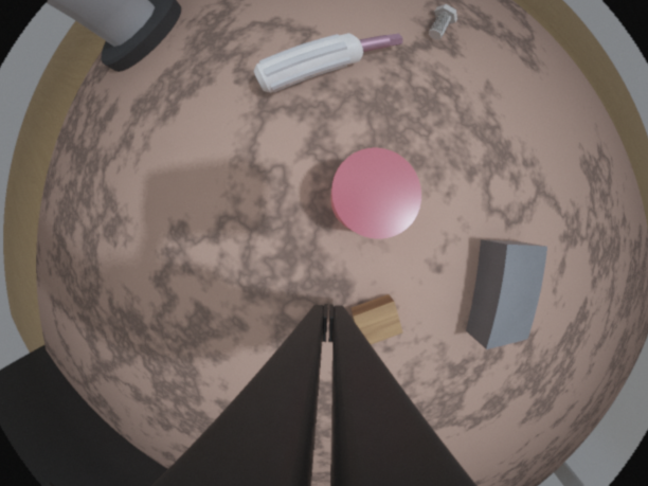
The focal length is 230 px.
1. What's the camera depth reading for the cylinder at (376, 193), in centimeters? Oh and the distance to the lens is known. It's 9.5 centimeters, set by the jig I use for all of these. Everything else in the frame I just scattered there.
9.5
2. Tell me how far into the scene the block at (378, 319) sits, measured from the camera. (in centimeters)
12.7
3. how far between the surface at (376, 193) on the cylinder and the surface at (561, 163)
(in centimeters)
20.9
